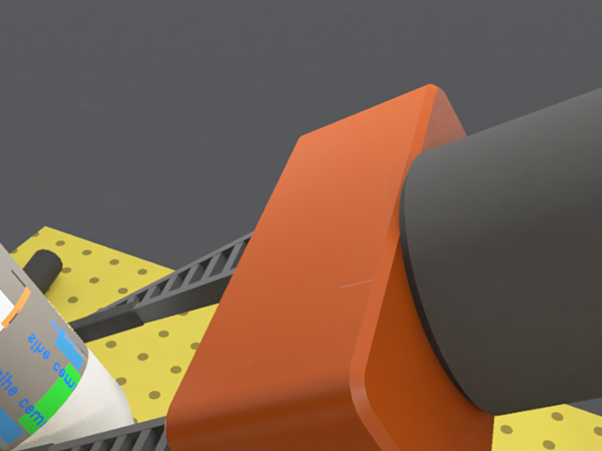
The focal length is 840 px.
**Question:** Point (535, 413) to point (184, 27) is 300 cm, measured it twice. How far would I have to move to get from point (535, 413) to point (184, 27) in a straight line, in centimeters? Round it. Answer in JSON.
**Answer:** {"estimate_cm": 300}

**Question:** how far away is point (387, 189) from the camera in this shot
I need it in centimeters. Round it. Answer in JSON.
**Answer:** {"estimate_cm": 27}

